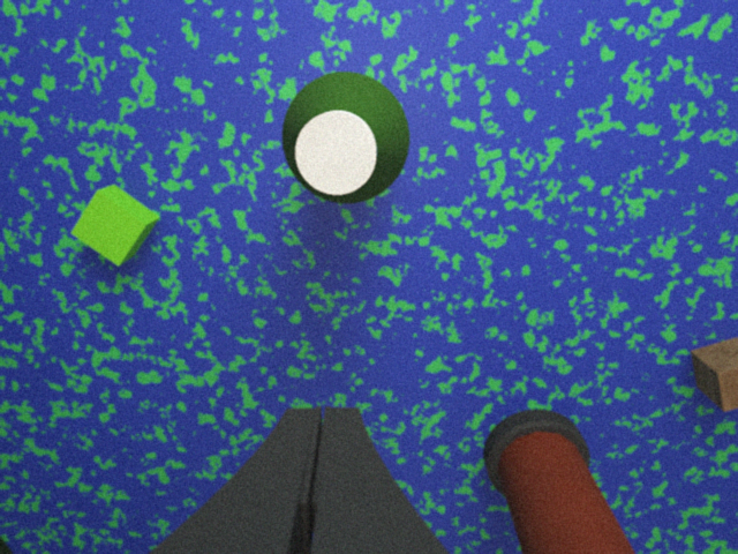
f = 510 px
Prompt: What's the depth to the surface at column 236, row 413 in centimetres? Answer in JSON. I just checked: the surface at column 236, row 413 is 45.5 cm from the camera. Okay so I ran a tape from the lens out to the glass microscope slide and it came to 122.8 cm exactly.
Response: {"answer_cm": 45.5}

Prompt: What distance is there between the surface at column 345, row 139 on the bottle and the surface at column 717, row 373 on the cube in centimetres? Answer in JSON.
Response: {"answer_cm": 36.6}

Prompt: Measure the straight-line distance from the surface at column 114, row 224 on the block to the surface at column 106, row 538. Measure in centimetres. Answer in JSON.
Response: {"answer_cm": 33.9}

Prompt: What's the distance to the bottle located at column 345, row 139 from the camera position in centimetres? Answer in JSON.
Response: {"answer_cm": 18.6}

